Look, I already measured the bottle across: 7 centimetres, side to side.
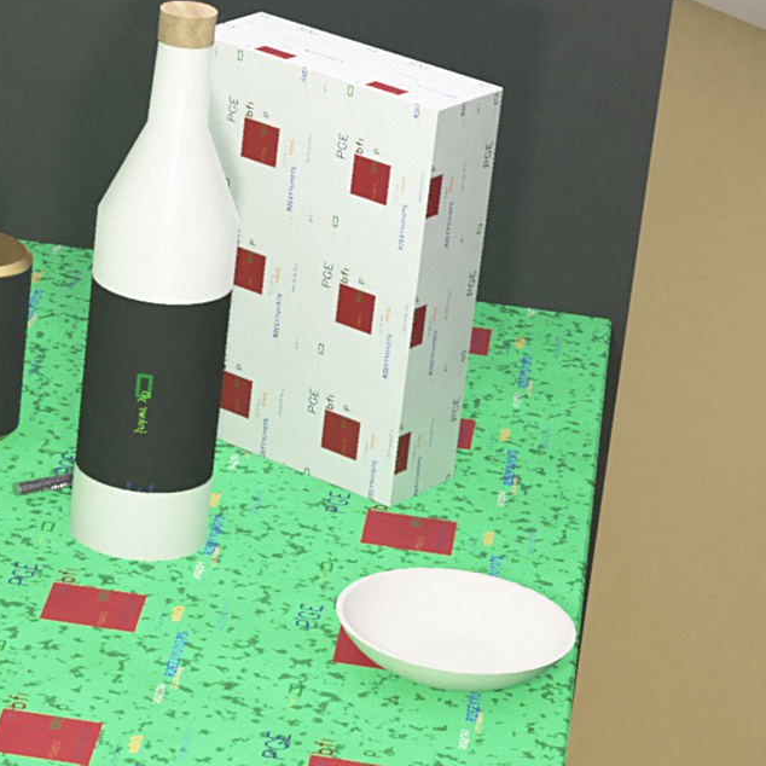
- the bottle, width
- 7 centimetres
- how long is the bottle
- 29 centimetres
